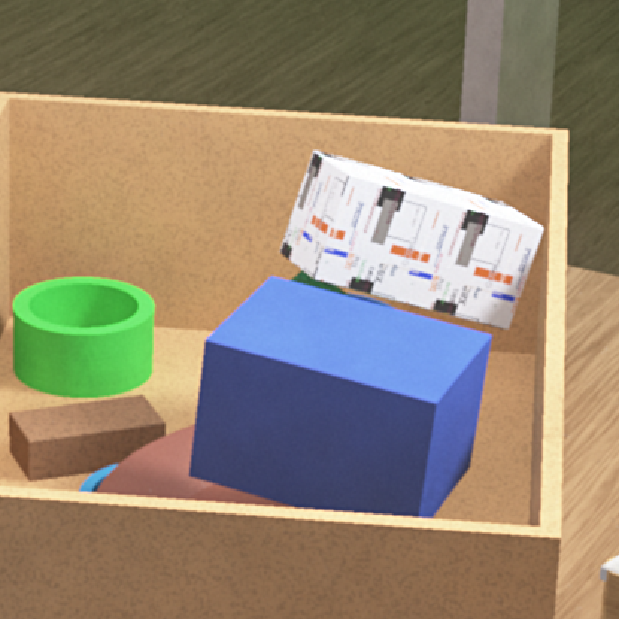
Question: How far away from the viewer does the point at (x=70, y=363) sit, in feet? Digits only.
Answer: 6.5

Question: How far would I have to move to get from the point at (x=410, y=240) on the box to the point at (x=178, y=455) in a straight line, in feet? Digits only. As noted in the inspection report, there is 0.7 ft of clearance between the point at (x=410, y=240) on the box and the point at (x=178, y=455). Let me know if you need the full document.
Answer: 0.7

